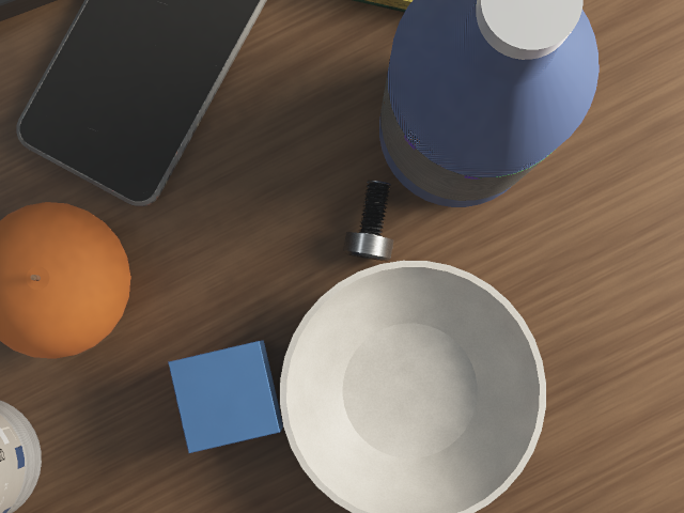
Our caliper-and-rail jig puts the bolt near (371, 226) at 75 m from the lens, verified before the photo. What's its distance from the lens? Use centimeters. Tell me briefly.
Roughly 75 cm. The 75 m figure must have the wrong number or unit.
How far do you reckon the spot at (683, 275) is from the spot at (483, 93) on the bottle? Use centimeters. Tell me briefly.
They're about 26.3 cm apart.
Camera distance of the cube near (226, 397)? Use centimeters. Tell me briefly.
It's about 72 cm away.
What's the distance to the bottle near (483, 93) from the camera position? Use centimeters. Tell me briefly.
53.7 cm or so.
